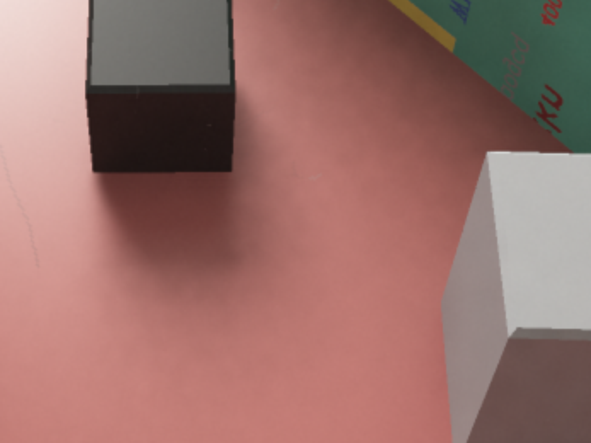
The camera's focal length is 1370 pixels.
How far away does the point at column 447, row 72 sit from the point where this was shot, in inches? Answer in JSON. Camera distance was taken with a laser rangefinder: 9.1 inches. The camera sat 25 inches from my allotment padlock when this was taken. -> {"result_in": 9.1}
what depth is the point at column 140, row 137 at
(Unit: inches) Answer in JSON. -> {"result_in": 8.1}
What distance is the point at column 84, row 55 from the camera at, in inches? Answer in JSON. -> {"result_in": 9}
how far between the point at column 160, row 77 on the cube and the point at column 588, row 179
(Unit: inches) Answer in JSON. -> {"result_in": 2.5}
